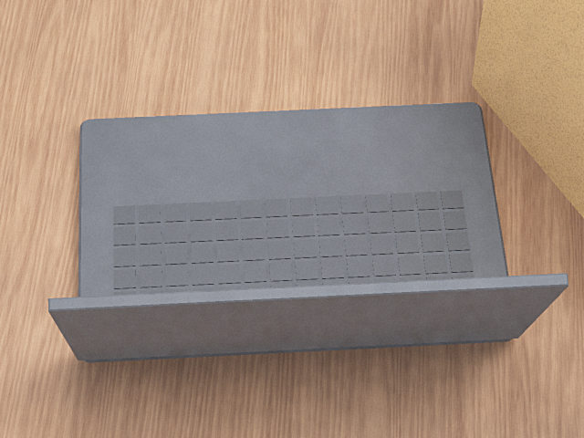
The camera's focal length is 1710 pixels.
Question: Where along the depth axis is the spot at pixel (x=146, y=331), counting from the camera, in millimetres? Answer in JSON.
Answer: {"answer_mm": 1112}

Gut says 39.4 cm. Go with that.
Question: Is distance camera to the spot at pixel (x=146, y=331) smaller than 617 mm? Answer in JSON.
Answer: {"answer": false}

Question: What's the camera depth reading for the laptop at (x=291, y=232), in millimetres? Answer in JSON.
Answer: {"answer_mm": 1271}

